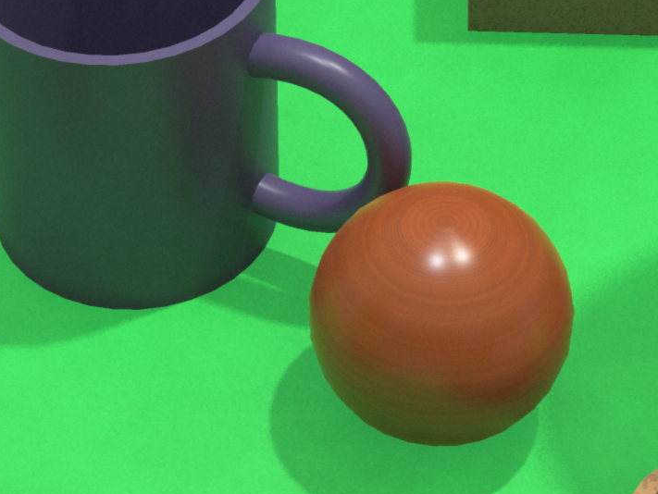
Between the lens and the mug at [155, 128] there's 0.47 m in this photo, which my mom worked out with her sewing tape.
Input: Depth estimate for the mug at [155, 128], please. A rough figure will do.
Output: 0.47 m
